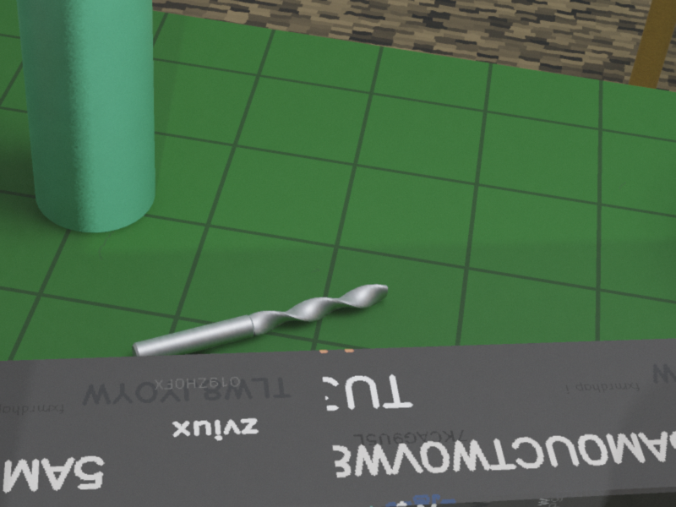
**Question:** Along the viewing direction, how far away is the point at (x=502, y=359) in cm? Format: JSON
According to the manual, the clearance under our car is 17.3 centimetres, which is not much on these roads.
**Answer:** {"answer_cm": 30.2}

